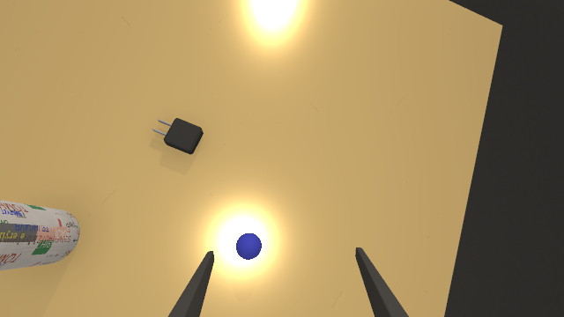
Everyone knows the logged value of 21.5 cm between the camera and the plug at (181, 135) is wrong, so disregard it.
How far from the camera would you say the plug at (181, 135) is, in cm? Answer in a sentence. It's 31.2 cm away.
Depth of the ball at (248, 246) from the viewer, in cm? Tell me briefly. Looks like 27.8 cm.
